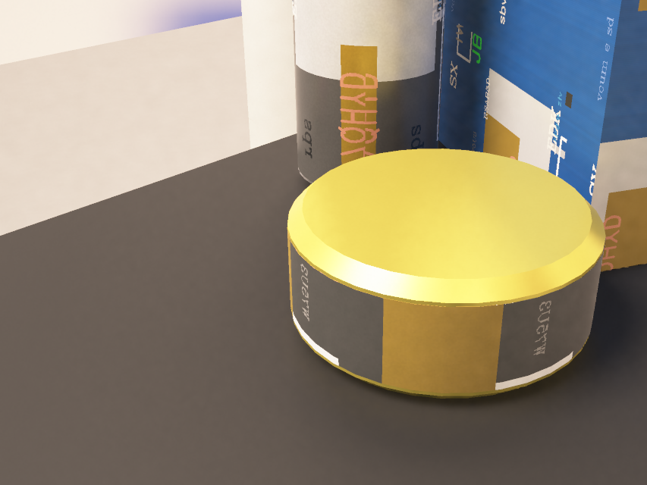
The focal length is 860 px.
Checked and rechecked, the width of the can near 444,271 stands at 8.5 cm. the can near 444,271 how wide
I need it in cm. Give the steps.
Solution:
Real span = 8.5 cm (as stated)
Answer: 8.5 cm
